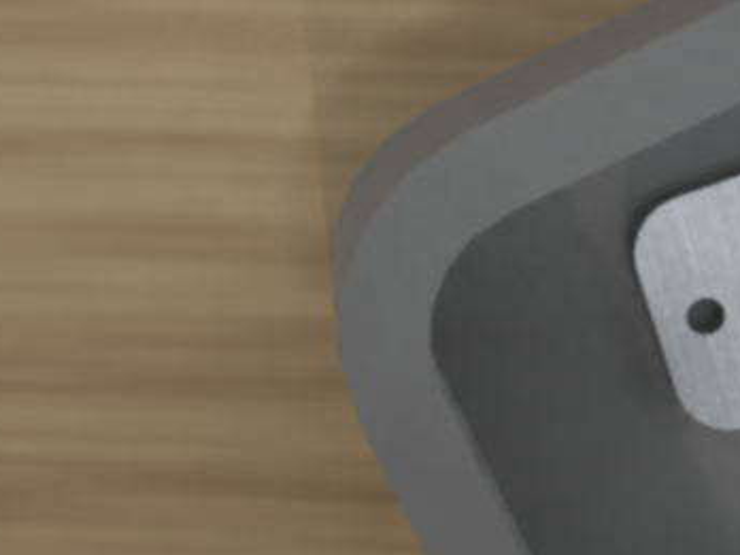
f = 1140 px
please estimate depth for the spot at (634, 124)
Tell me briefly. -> Close to 3.7in.
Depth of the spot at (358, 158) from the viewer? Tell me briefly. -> Depth: 4.8in.
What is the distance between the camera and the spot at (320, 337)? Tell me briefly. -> Maybe 5in.
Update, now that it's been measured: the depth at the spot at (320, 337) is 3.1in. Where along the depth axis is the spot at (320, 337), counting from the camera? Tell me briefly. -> That's given as 3.1in.
